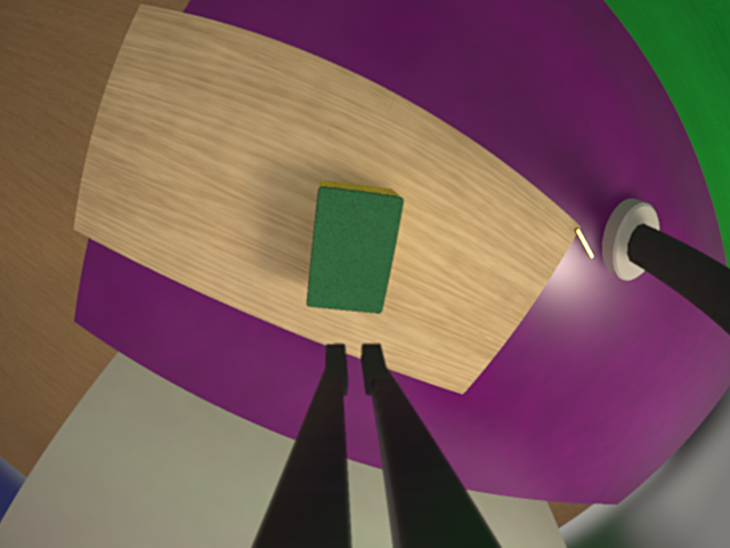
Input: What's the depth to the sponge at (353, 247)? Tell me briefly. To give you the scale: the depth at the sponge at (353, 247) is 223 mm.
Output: That's given as 223 mm.
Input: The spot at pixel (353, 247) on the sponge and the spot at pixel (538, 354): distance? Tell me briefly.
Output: Straight line: 266 mm.
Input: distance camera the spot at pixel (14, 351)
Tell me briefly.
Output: That's 1091 mm.
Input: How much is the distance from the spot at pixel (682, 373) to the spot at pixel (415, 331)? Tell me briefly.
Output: It comes to 658 mm.
